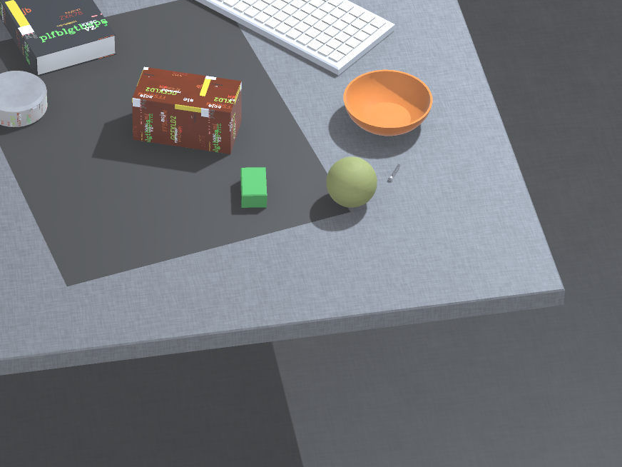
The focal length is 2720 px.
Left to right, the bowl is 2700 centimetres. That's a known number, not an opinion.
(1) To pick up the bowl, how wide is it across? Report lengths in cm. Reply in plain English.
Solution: Roughly 12 centimetres. The 2700 centimetres figure must have the wrong number or unit.
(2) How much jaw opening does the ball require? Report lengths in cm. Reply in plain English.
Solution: roughly 7 centimetres
